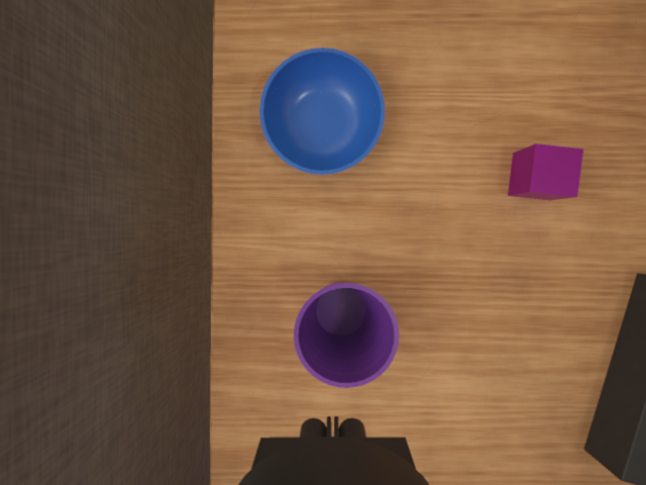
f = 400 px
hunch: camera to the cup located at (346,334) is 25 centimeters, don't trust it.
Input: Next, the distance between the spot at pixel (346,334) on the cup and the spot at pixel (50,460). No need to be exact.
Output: around 23 centimeters
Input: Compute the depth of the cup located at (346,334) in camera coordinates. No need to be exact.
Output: around 33 centimeters
